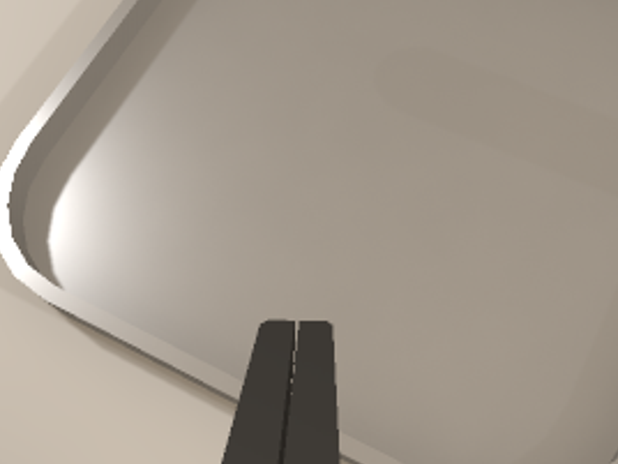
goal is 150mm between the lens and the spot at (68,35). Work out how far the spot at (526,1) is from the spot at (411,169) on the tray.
71mm

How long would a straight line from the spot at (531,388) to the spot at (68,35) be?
190mm

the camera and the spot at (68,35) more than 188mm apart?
yep

